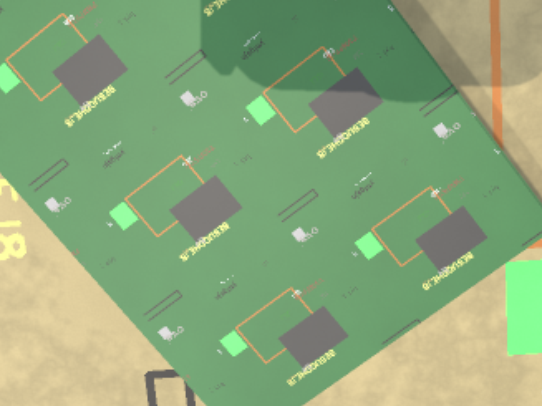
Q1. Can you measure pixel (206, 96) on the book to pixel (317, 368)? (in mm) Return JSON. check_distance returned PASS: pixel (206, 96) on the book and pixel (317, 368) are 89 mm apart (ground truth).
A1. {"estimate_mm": 89}

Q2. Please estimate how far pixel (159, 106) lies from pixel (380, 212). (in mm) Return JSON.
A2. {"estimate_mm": 70}

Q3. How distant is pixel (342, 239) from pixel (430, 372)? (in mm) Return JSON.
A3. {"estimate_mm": 54}

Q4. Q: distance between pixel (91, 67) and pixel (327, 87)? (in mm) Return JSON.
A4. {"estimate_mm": 66}

